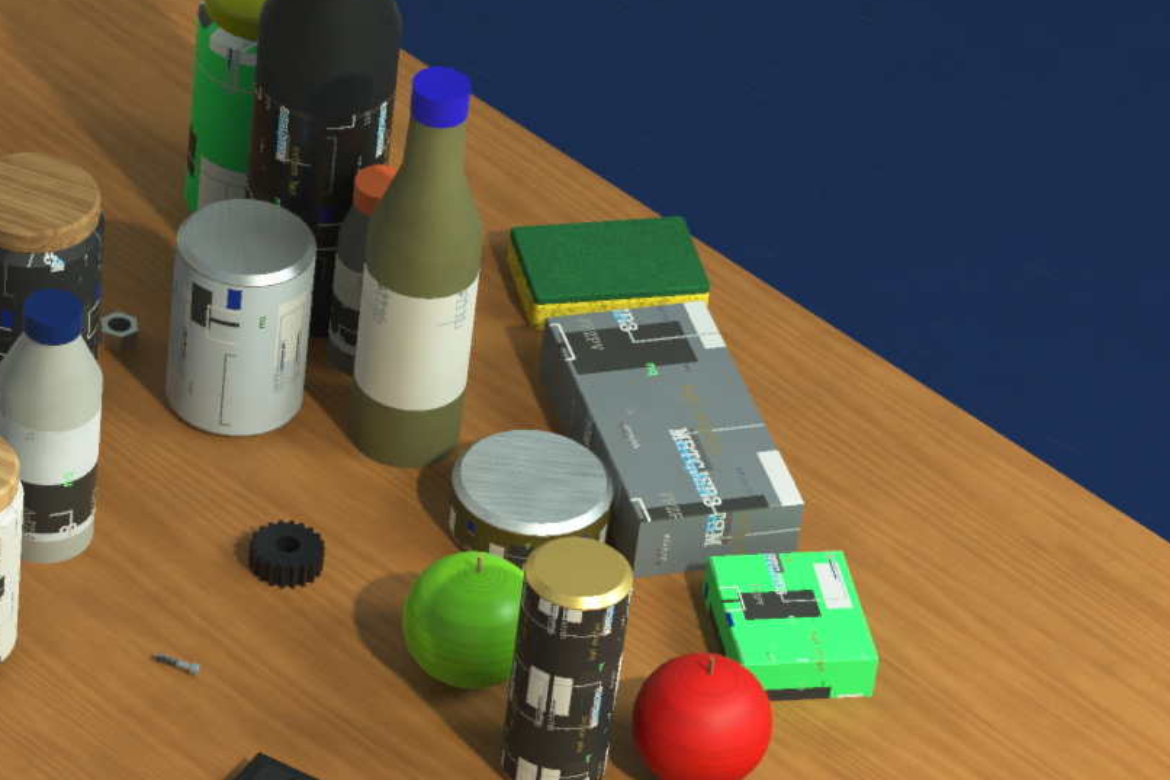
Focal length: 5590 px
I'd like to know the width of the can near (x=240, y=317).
Roughly 7 centimeters.

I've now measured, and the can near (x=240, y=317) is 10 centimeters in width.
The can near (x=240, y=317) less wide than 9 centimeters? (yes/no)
no

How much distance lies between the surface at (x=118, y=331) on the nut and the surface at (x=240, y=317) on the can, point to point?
17 centimeters

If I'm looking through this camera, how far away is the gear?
402 centimeters from the camera.

